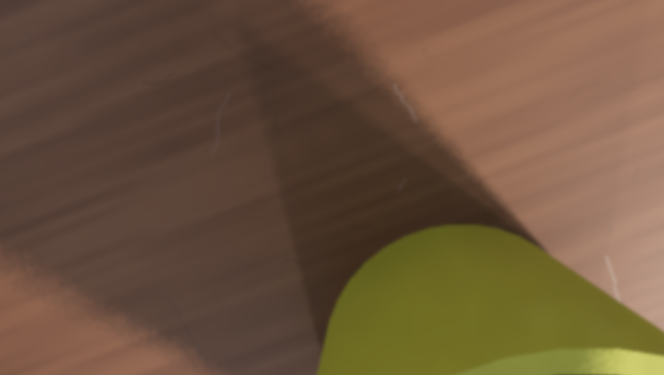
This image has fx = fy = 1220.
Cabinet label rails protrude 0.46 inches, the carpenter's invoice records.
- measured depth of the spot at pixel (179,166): 9 inches
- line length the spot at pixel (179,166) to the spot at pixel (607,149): 3 inches
